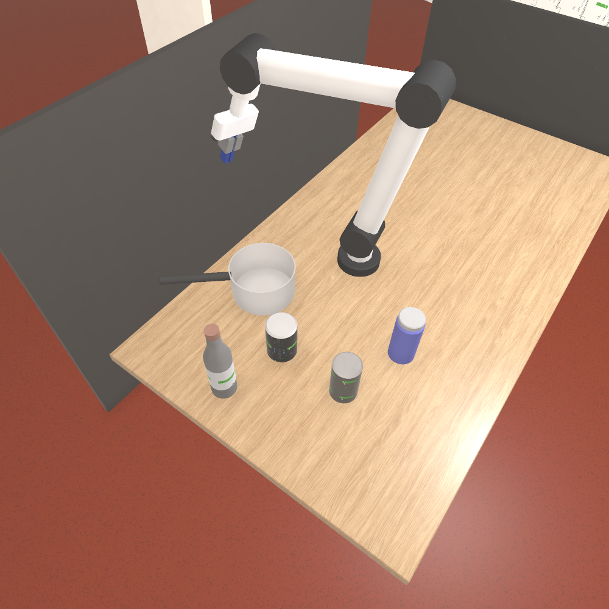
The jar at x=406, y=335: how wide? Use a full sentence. The jar at x=406, y=335 measures 2.4 in across.
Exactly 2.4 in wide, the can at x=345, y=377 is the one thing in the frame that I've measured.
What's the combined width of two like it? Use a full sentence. That would be 4.8 in.
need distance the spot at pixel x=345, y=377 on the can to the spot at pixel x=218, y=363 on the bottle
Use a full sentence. The vector from the spot at pixel x=345, y=377 on the can to the spot at pixel x=218, y=363 on the bottle has a length of 10.3 in.
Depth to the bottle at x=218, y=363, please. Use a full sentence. The z-distance from the camera to the bottle at x=218, y=363 is 40.1 in.
